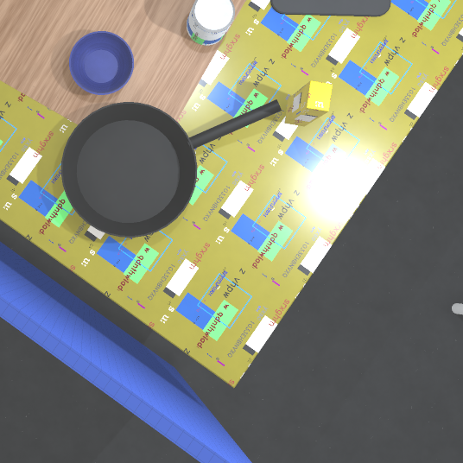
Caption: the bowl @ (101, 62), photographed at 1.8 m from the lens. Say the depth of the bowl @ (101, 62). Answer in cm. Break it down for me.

Distance from the camera ≈ 180.0 cm, as given
No estimate is needed, so the answer is 180.0 cm.
